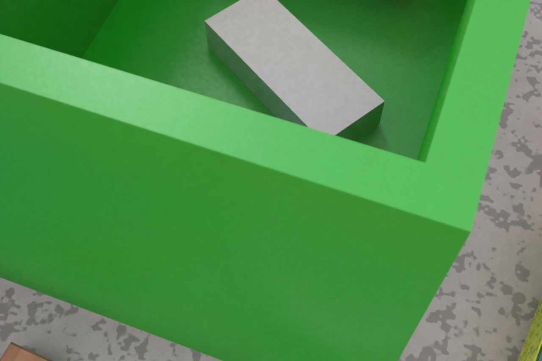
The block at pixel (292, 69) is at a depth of 0.332 meters.
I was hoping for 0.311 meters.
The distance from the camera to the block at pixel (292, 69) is 0.332 meters.
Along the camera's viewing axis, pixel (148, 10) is 0.376 meters out.
